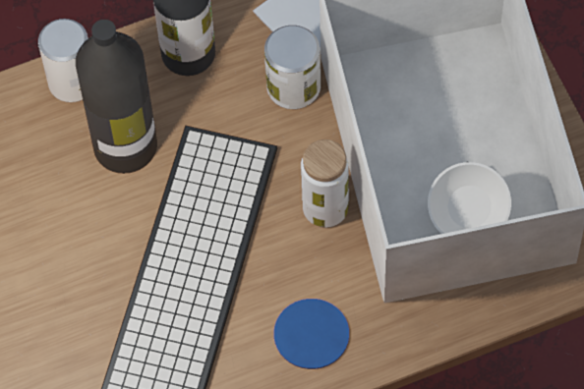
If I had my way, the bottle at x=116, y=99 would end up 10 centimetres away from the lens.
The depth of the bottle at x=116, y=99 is 292 centimetres.
